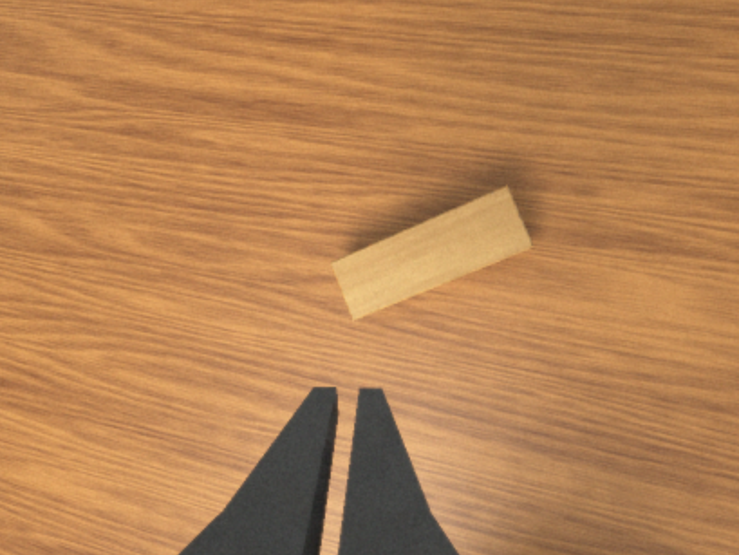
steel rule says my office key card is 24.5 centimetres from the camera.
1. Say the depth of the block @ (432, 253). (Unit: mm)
207 millimetres.
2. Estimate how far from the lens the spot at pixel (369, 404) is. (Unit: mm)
95 millimetres.
